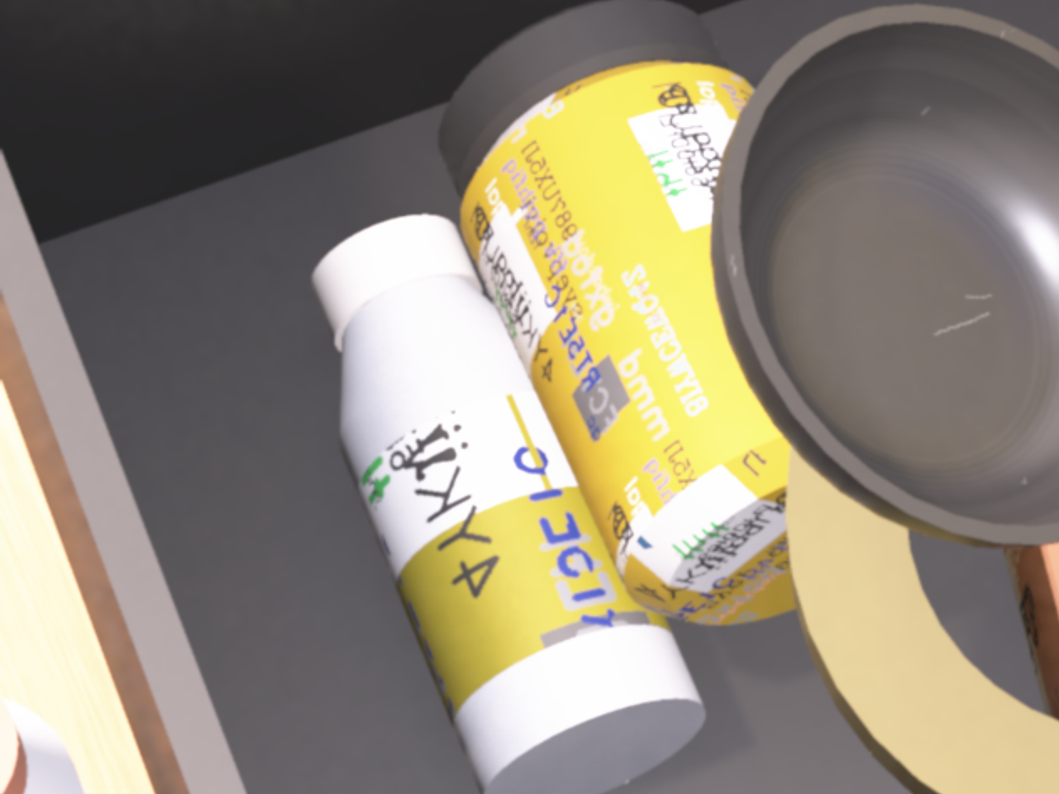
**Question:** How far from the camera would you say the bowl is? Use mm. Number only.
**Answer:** 643

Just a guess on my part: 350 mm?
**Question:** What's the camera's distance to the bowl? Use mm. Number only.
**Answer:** 643

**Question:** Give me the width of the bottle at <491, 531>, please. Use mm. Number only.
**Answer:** 38

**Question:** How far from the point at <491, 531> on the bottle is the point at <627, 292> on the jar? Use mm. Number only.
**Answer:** 54

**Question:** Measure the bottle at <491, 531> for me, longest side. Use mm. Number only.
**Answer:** 114

